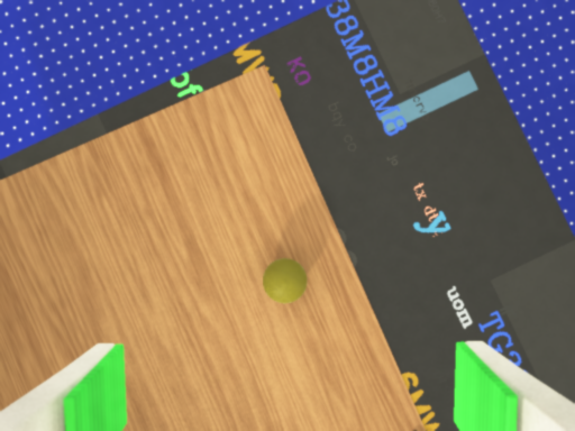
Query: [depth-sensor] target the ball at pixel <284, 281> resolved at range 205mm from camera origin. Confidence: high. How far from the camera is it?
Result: 205mm.
